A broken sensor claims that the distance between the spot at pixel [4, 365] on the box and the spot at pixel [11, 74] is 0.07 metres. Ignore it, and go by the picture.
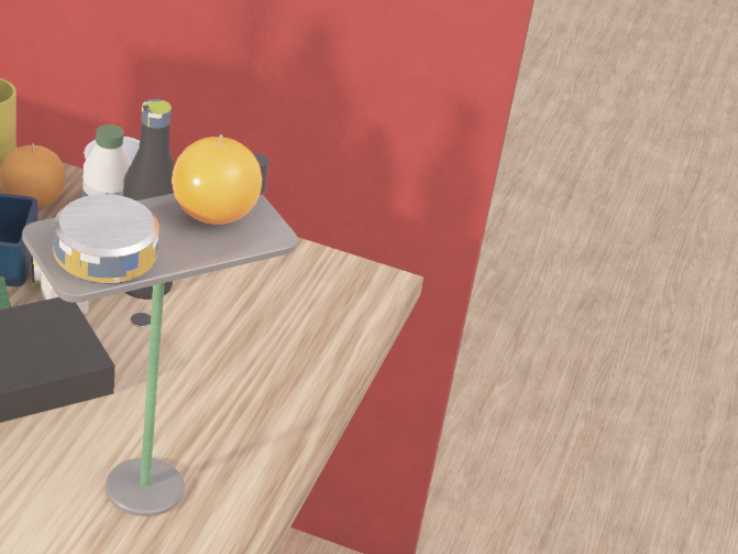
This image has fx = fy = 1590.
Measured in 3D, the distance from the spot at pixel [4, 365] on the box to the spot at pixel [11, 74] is 0.8 metres.
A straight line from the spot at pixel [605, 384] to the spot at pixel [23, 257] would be 1.51 metres long.
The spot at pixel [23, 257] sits 1.73 metres from the camera.
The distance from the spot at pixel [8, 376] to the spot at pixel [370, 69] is 0.72 metres.
